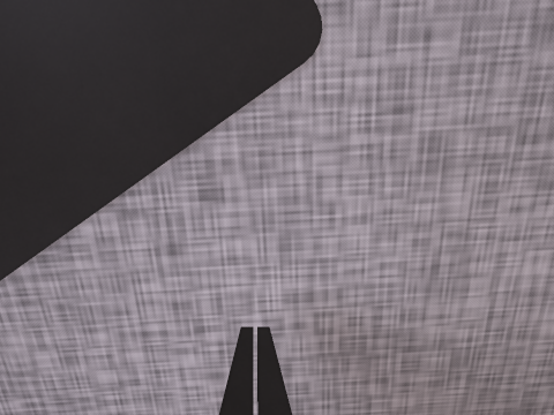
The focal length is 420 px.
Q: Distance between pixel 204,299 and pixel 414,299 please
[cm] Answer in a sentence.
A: A straight line from pixel 204,299 to pixel 414,299 would be 7.3 centimeters long.
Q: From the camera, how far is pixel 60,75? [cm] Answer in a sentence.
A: Measured from the camera, pixel 60,75 is 11.3 centimeters away.
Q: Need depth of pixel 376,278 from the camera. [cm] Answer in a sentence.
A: Pixel 376,278 sits 14.5 centimeters from the camera.
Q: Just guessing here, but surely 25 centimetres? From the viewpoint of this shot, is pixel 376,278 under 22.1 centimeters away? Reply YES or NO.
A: YES
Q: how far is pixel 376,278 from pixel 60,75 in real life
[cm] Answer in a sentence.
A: Pixel 60,75 and pixel 376,278 are 11.5 centimeters apart.
